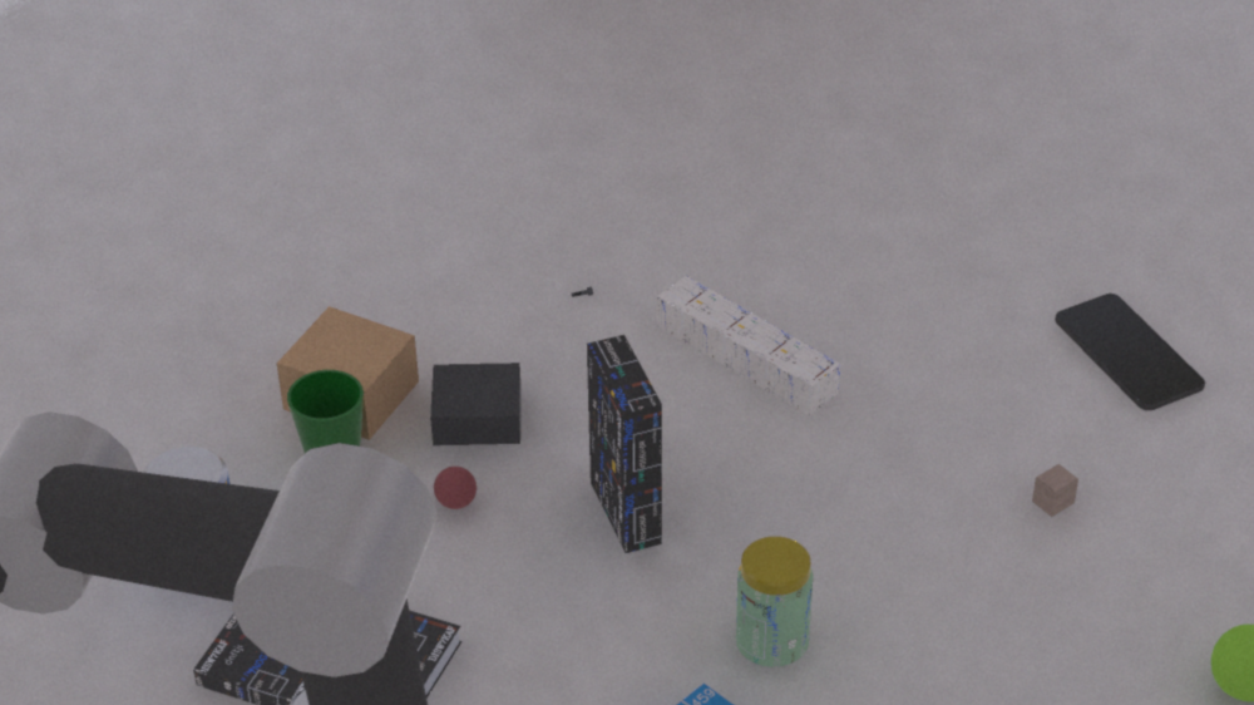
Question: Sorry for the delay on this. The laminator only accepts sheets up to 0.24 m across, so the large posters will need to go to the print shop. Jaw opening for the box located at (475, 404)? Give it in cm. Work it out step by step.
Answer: Distance: about 226.6 cm
Opposite edges: (432, 403), (521, 403)
Apparent span = 521 - 432 = 89 px
Focal length: about 2410 px
Actual span = distance * apparent span / focal length = 226.6 * 89 / 2410 = 8.4 cm
